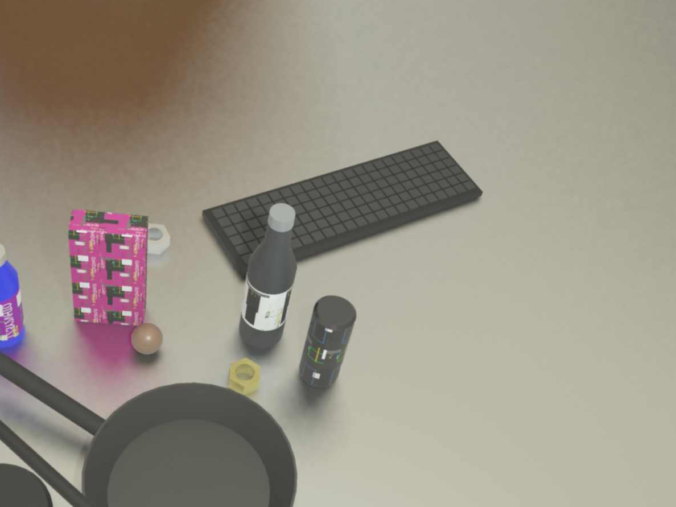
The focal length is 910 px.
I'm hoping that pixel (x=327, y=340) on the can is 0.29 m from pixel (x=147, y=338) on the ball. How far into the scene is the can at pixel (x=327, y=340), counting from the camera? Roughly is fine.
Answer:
It's roughly 1.1 m from the lens.
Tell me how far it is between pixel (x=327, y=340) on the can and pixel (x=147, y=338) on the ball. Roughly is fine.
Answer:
0.23 m
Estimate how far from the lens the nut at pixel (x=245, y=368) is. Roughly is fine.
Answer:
It's about 1.17 m away.
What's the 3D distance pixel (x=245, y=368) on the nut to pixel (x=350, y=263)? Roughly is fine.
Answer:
Looks like 0.25 m.
